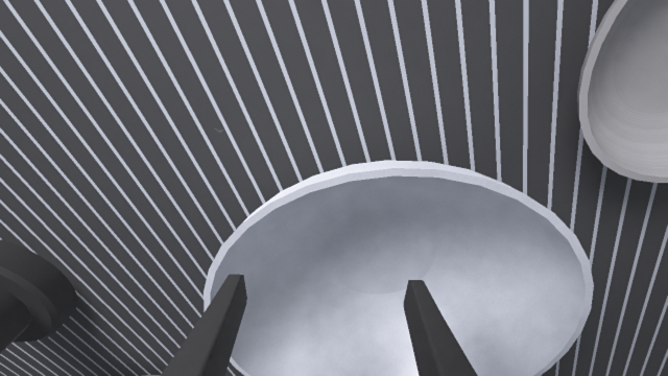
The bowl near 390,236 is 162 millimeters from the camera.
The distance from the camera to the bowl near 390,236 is 162 millimeters.
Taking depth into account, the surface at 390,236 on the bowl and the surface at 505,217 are 57 millimeters apart.
